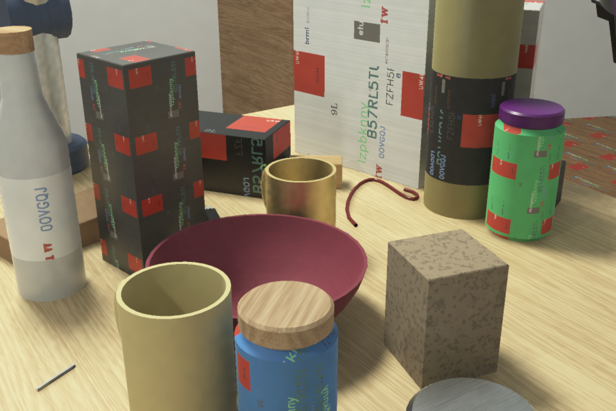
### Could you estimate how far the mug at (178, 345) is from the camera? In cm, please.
Depth: 45.3 centimeters.

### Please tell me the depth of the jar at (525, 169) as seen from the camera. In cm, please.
Roughly 72.7 centimeters from the viewpoint.

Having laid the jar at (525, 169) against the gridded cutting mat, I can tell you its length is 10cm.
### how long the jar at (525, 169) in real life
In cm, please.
10 centimeters.

